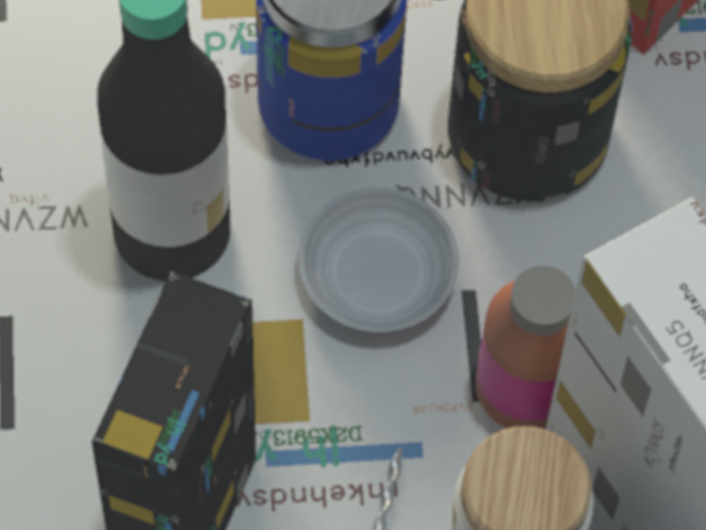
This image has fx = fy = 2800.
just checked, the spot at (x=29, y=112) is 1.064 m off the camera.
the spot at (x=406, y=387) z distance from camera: 1.018 m
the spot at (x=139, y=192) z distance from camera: 0.973 m
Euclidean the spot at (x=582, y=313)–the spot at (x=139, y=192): 0.169 m
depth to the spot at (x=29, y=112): 1.064 m
